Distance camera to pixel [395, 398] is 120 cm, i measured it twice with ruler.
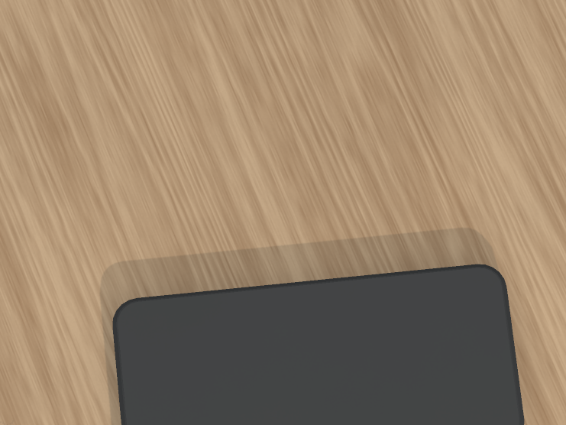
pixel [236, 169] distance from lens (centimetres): 123.8
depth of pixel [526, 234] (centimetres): 123
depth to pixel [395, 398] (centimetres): 120
